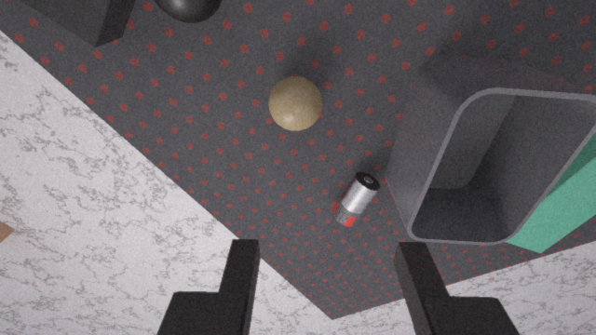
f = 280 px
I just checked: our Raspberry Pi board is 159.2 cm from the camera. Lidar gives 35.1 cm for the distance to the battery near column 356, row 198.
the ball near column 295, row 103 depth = 26 cm
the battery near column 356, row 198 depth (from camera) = 35.1 cm
